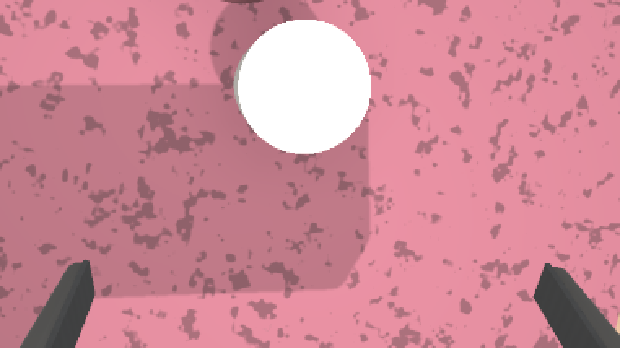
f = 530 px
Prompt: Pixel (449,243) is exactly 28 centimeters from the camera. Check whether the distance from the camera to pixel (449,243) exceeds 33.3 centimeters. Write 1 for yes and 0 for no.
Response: 0

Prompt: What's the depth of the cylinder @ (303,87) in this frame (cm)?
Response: 19.4 centimeters.

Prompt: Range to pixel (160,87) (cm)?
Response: 24.1 centimeters.

